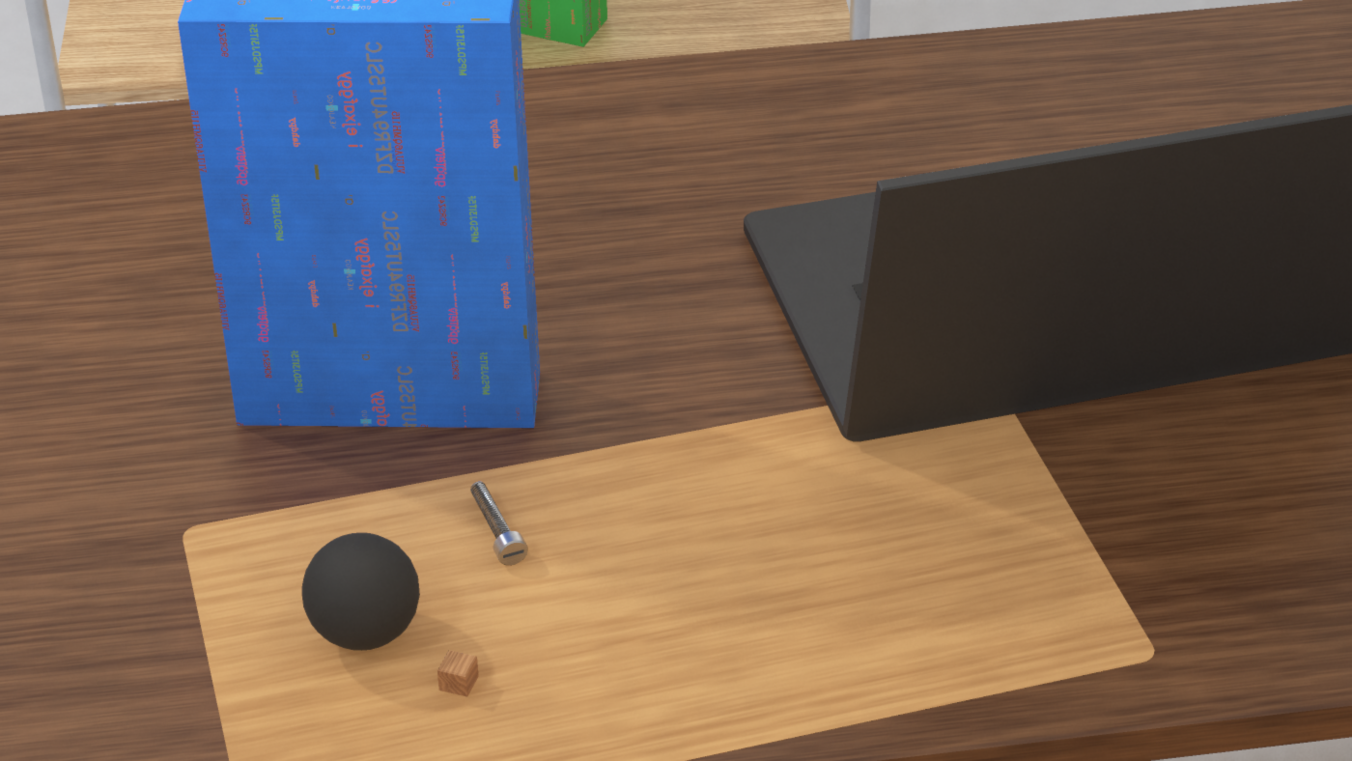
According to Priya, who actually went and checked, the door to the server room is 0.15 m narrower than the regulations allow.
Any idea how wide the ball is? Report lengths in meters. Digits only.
0.07
